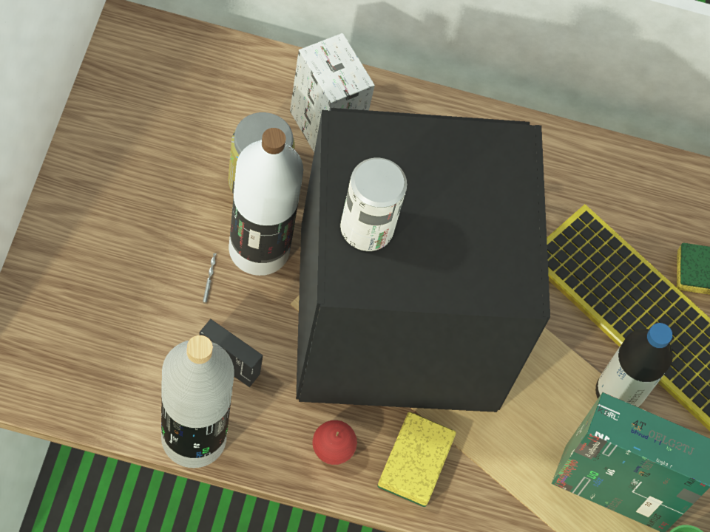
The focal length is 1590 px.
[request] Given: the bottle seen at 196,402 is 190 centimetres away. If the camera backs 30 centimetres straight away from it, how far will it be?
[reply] 220 centimetres
